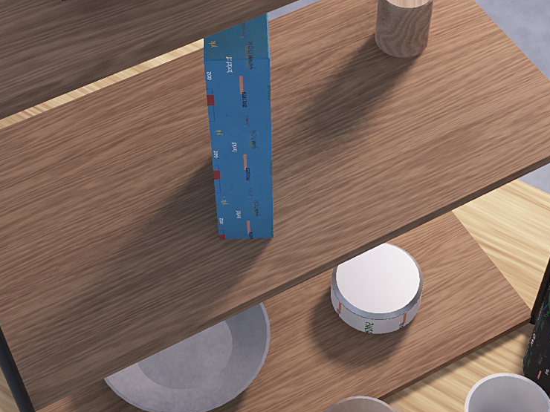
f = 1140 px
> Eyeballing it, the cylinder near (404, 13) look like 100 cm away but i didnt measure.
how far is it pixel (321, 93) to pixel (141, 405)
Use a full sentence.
Going straight from pixel (321, 93) to pixel (141, 405) covers 32 cm.
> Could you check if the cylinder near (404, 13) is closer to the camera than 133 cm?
Yes.
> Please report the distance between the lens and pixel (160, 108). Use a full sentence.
In camera coordinates, pixel (160, 108) has a depth of 87 cm.
